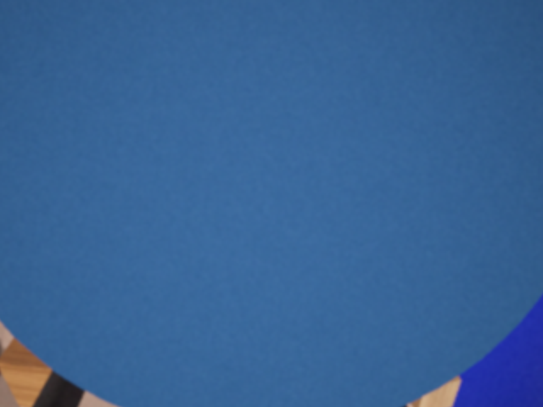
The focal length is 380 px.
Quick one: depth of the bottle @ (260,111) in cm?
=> 1.2 centimeters.
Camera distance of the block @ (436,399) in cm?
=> 21.7 centimeters.
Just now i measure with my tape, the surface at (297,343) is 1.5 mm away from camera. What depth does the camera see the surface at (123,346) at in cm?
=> 1.4 centimeters.
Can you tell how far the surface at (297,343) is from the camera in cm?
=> It looks closer to 1.5 centimeters, so I'd double-check that 1.5 mm.
